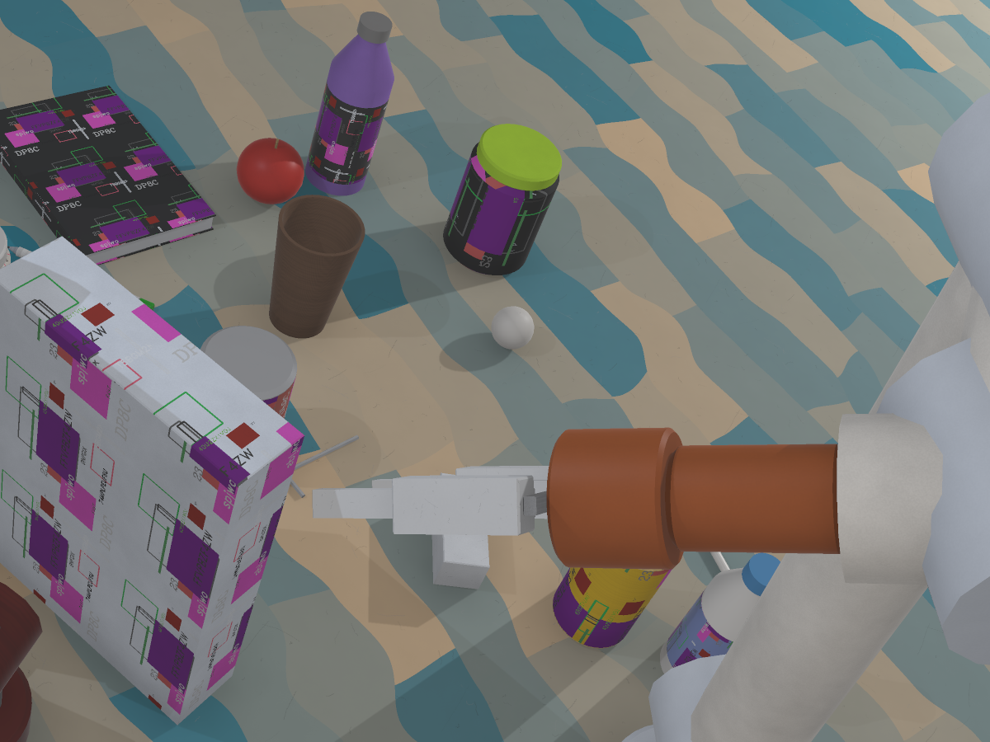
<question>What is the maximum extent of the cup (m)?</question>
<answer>0.125 m</answer>
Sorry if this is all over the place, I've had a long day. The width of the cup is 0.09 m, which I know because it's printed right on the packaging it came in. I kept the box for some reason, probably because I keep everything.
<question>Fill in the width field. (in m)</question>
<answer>0.09 m</answer>
